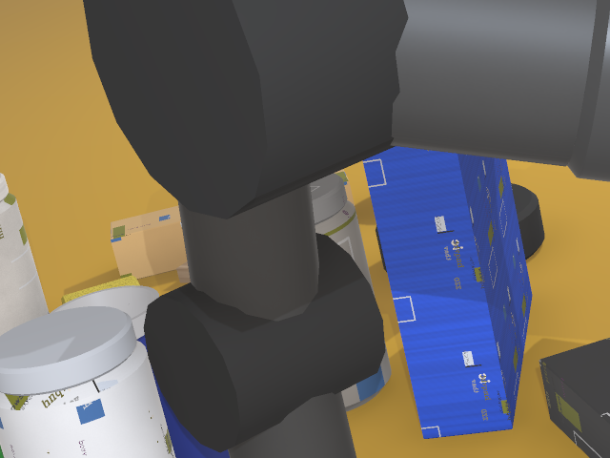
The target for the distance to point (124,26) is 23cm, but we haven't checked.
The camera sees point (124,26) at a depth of 43cm.
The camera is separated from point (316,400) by 81cm.
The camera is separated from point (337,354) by 80cm.
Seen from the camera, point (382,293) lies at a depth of 120cm.
